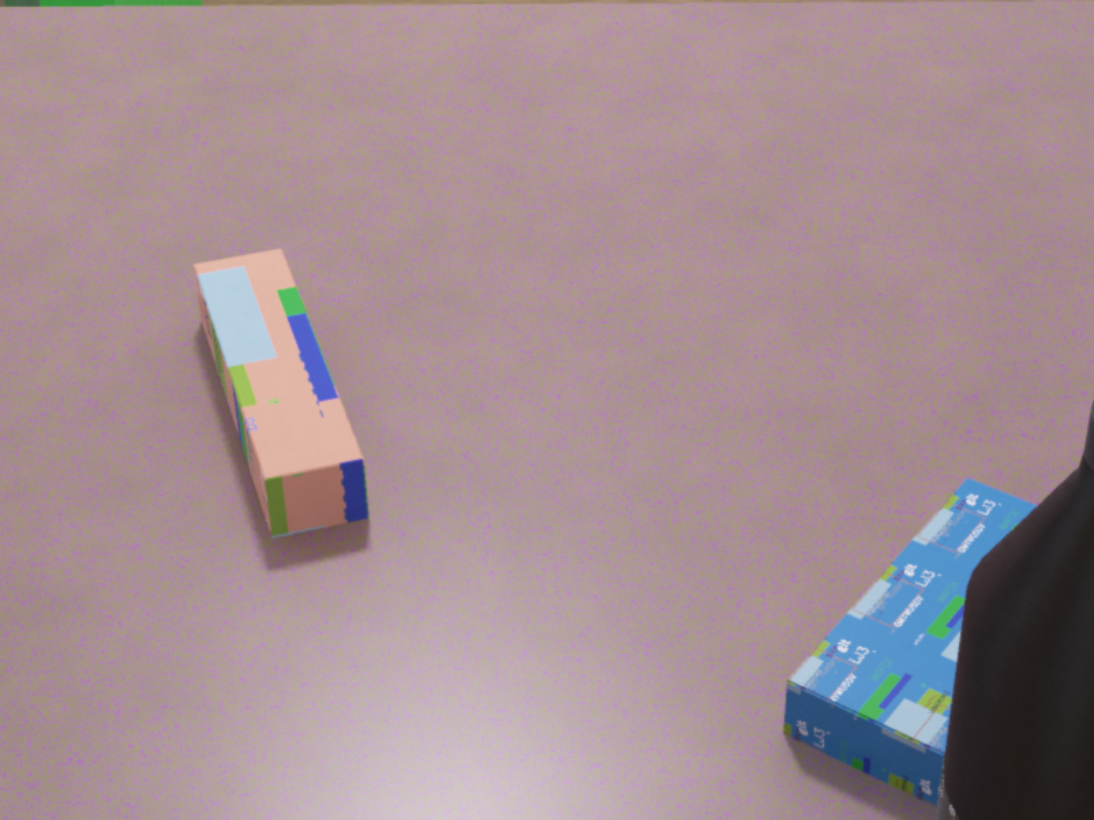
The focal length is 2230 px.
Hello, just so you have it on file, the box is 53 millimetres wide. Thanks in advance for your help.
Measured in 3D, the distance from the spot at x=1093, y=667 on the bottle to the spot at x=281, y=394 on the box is 551 millimetres.
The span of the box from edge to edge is 53 millimetres.
